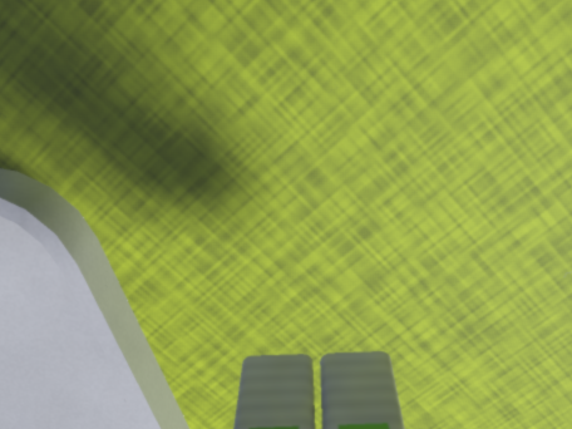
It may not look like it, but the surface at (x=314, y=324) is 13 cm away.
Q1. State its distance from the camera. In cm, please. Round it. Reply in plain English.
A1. That's 13 cm.

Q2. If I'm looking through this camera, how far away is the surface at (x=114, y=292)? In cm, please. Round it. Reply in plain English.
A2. The depth is 13 cm.

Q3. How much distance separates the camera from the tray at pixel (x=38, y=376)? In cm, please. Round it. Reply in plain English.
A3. The depth is 14 cm.

